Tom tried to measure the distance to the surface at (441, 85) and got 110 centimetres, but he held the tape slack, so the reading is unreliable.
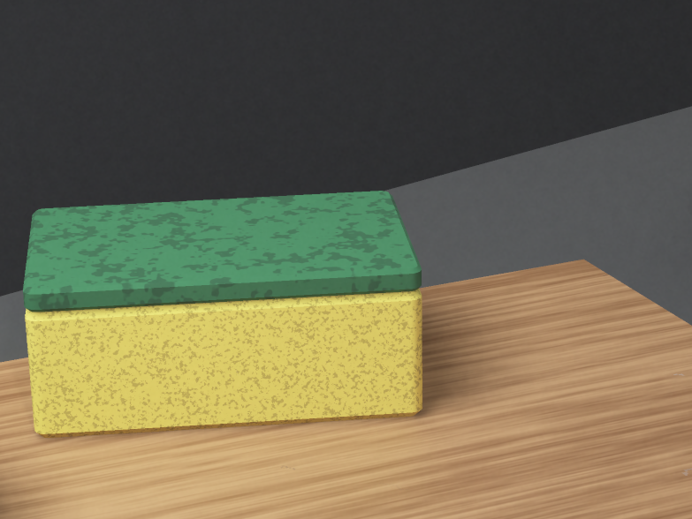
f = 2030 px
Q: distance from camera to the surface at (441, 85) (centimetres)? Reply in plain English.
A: About 111.1cm.
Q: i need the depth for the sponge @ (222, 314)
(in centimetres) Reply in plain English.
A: 49.4cm from the camera.
